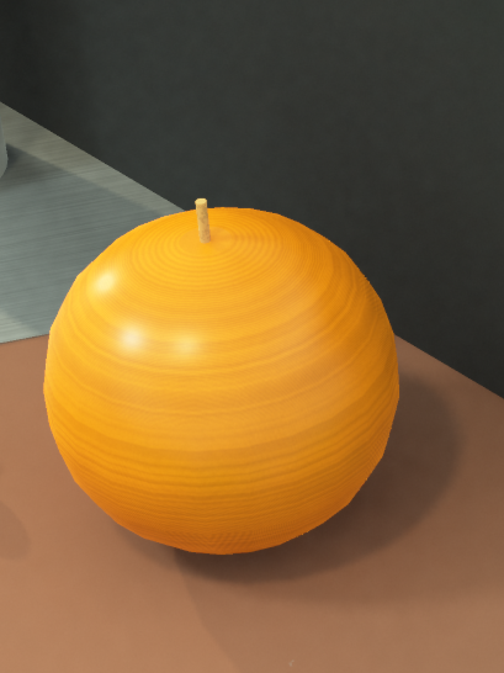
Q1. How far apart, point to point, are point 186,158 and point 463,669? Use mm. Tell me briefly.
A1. About 214 mm.

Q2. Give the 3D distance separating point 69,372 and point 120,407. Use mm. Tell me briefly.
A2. Around 18 mm, point to point.

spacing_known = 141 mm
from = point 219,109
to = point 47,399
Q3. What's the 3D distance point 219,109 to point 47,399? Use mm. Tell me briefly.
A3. The answer is 141 mm.

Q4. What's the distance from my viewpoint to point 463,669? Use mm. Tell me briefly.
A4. That's 469 mm.

